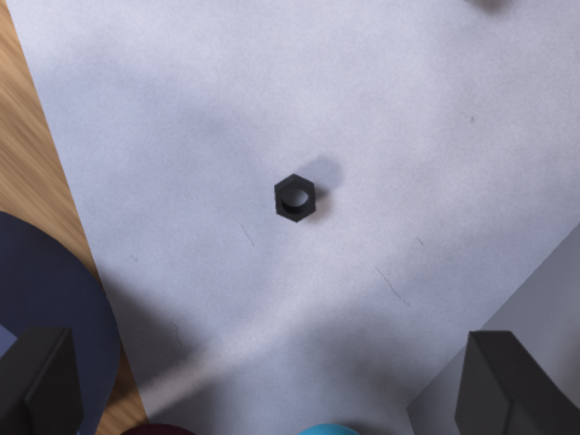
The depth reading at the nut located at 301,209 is 190 millimeters.
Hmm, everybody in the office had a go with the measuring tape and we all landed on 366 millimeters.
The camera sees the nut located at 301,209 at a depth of 366 millimeters.
